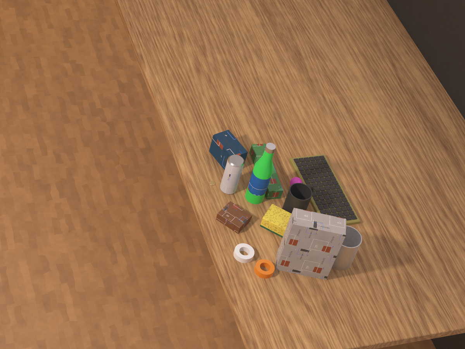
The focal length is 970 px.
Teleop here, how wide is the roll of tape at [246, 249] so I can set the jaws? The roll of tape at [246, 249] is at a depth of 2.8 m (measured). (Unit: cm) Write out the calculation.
Distance from the camera ≈ 280.0 cm, as given
Edge pixels: (234, 250), (253, 256)
Span in pixels = √((253 - 234)² + (256 - 250)²) = 20 px
Real span = distance from the camera · span in pixels / focal length = 280.0 · 20 / 970 = 5.8 cm
